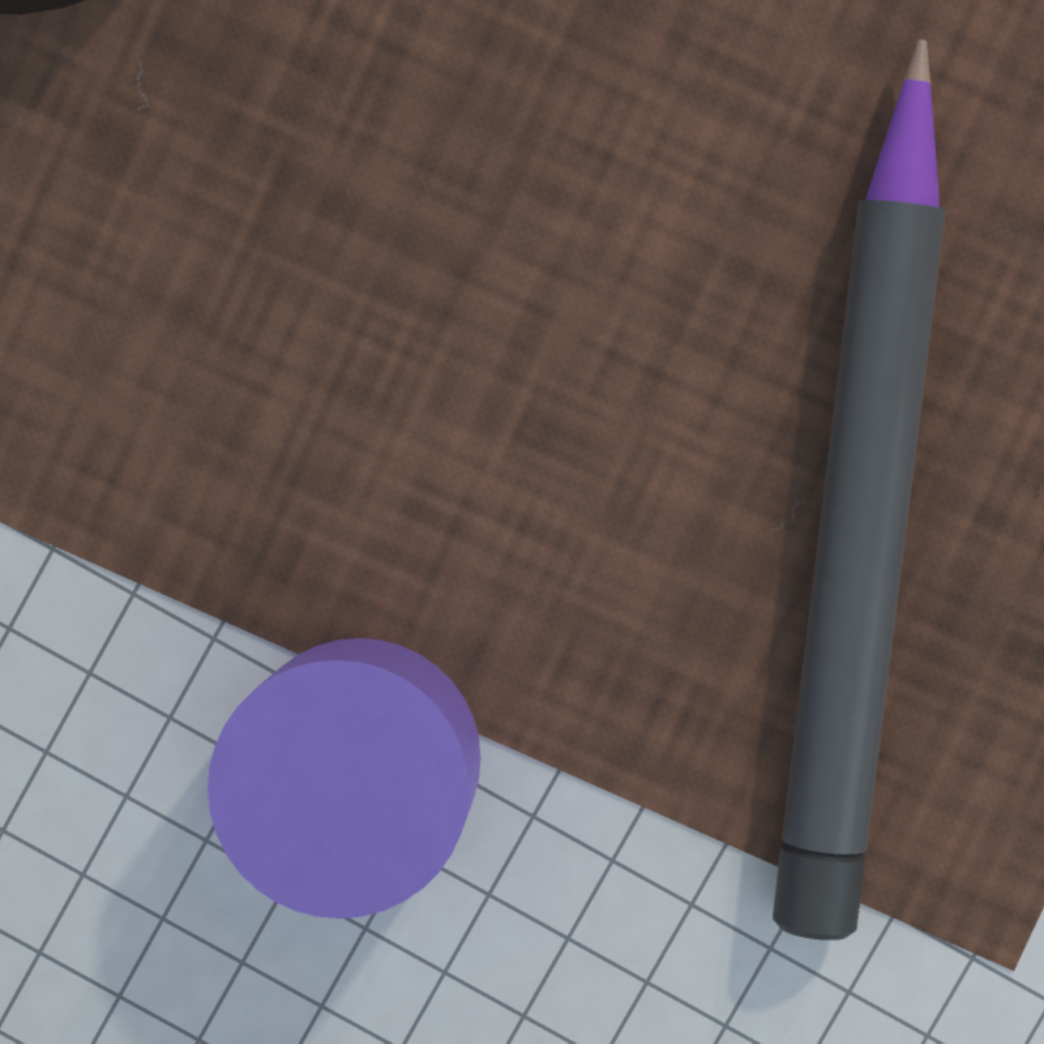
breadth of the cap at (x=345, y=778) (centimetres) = 3
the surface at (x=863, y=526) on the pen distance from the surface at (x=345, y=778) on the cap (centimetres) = 7
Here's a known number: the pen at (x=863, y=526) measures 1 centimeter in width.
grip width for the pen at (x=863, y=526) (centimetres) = 1
